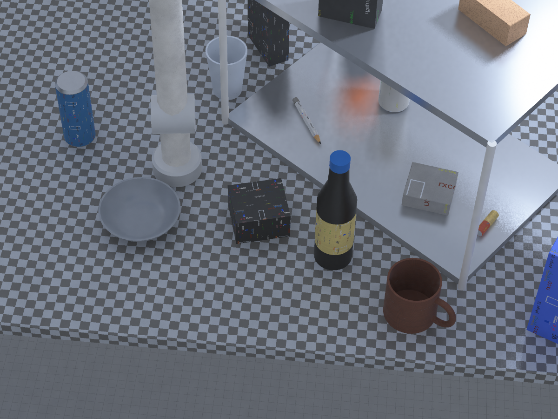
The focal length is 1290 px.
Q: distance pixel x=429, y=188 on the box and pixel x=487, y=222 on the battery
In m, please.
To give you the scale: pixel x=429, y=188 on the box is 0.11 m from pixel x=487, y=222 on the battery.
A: 0.11 metres
